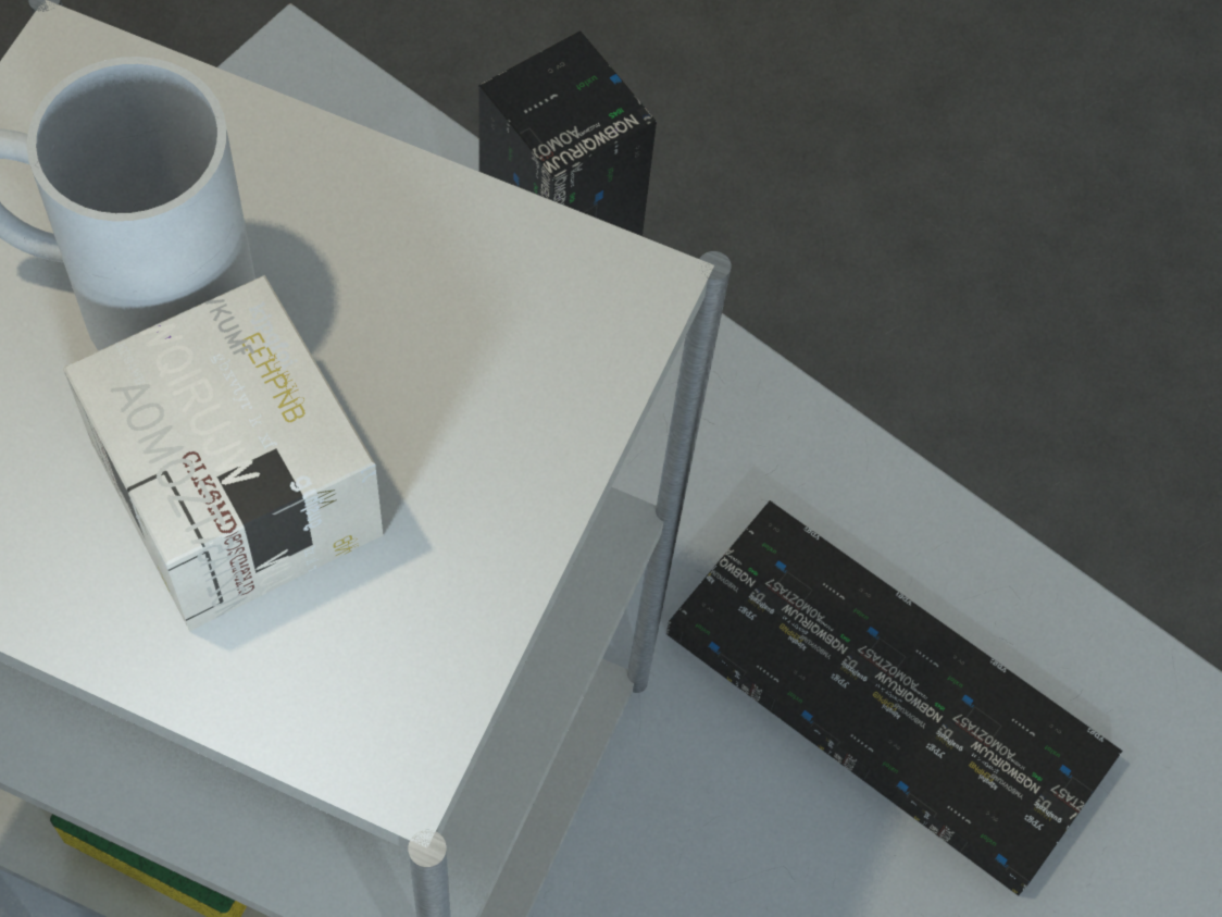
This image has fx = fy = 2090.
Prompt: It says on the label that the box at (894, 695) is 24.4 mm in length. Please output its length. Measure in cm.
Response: That 24.4 mm doesn't fit this picture. I'd estimate 24.4 cm.

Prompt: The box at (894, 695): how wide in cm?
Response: 10.3 cm

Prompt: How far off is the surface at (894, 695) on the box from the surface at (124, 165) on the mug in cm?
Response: 60.8 cm

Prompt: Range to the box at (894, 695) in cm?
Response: 118.1 cm

